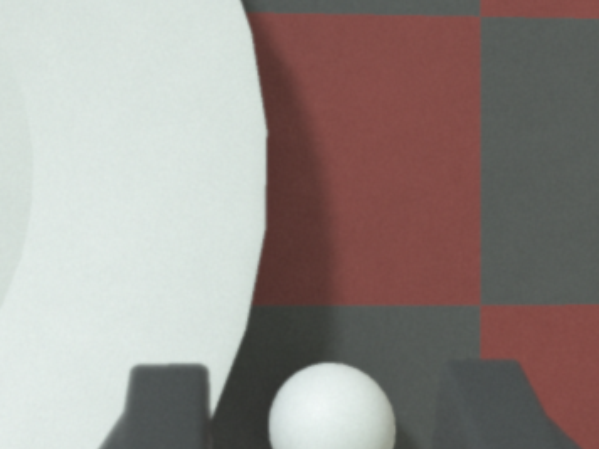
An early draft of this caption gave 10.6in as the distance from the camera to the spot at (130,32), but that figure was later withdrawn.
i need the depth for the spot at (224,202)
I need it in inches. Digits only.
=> 5.7
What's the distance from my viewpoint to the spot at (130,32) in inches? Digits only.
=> 5.8
